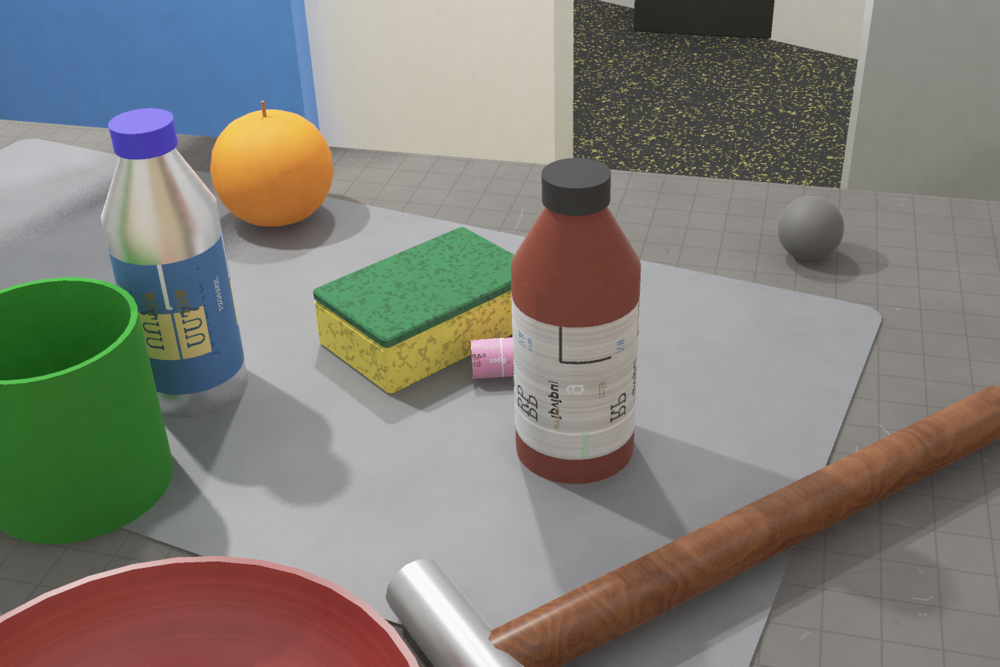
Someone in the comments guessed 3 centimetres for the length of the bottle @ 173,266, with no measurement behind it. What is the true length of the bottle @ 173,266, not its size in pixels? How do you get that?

Distance from the camera: about 60.3 cm
Endpoints: (135, 110), (205, 414)
Size in pixels = sqrt((205 - 135)^2 + (414 - 110)^2) = 312 px
Focal length: about 1210 px
Physical size = distance from the camera * size in pixels / focal length = 60.3 * 312 / 1210 = 15.5 cm
